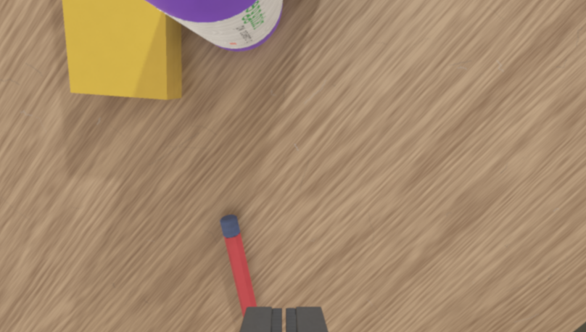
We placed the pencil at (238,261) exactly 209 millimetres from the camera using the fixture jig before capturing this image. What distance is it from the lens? 209 millimetres.
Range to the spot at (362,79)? Around 194 millimetres.
